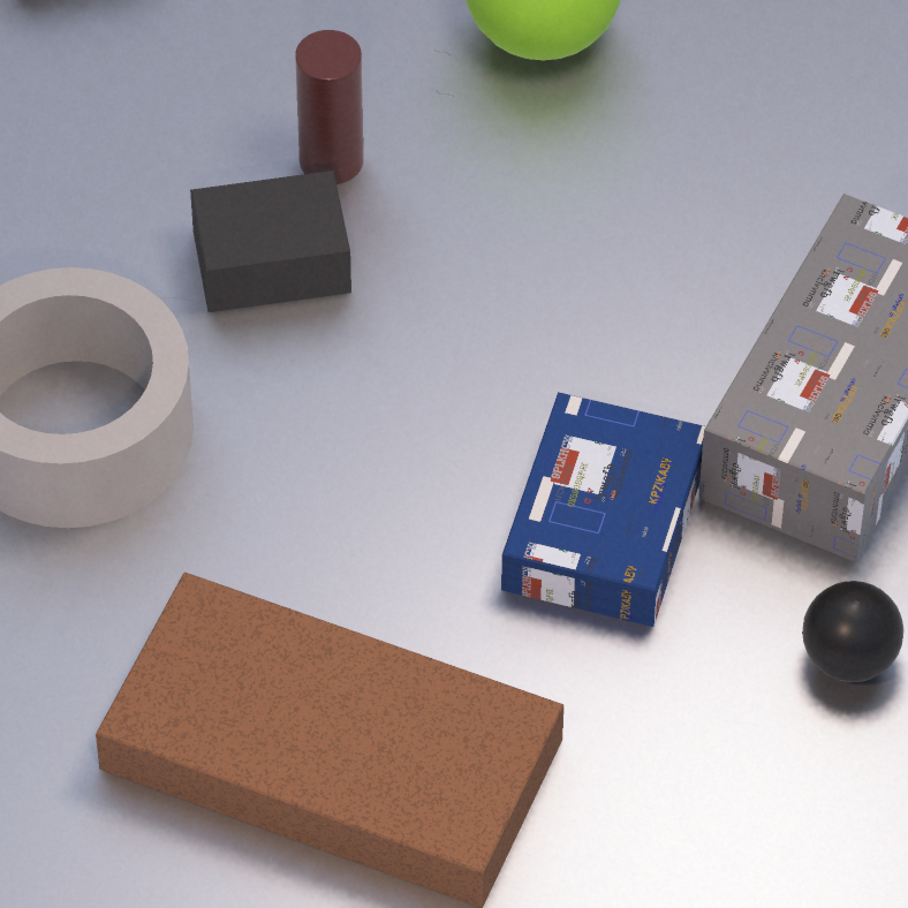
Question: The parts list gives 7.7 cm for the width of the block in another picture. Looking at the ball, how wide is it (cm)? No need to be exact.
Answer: 4 cm.

